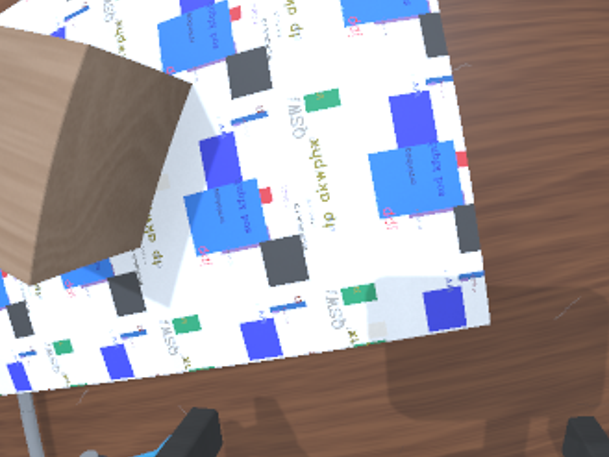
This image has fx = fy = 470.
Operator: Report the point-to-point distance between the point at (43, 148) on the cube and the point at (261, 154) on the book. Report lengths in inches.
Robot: approx. 2.3 inches
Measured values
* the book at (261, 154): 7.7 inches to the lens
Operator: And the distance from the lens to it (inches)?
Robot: 7.7 inches
